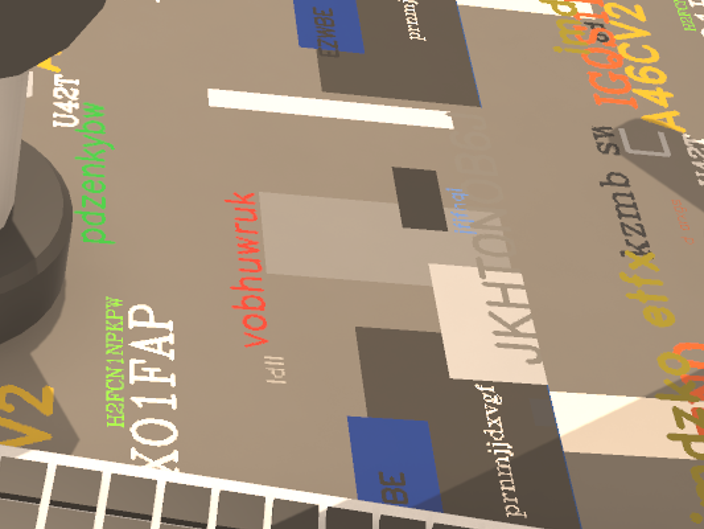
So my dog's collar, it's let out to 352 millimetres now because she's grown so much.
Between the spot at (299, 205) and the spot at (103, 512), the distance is 204 millimetres.
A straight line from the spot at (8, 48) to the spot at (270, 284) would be 183 millimetres long.
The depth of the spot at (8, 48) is 645 millimetres.
